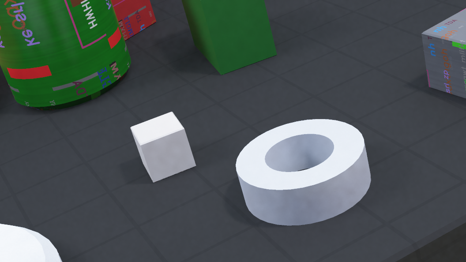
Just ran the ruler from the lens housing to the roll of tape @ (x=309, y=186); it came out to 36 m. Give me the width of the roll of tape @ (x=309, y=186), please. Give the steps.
36 m can't be right, so I'll go by the picture.
Distance from the camera: about 35.7 cm
Edge pixels: (241, 188), (366, 156)
Span in pixels = sqrt((366 - 241)^2 + (188 - 156)^2) = 129 px
Focal length: about 810 px
Actual span = distance from the camera * span in pixels / focal length = 35.7 * 129 / 810 = 5.7 cm
